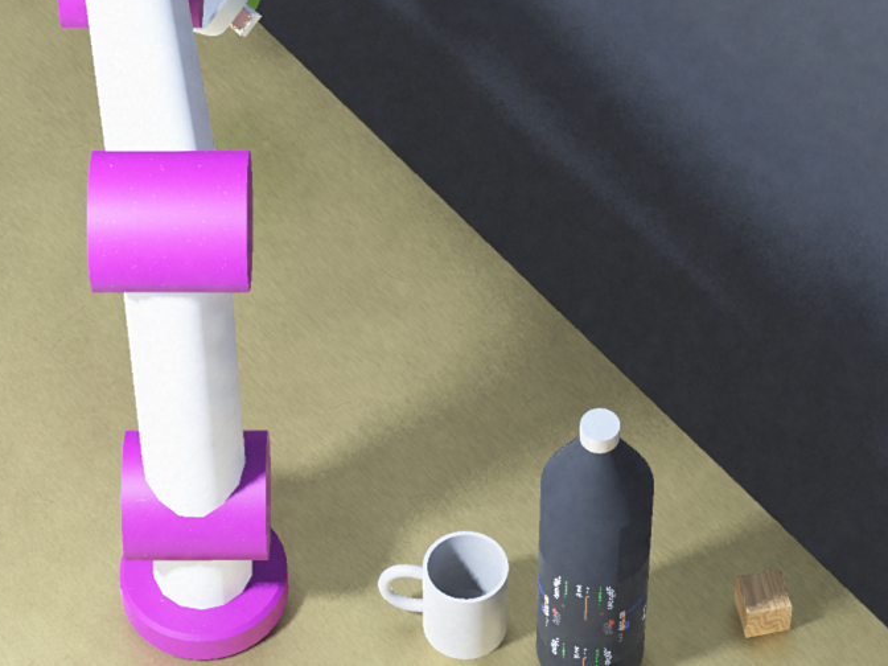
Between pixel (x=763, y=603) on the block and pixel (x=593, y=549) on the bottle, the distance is 0.2 m.
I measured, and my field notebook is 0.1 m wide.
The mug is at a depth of 3.5 m.
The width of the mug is 0.1 m.
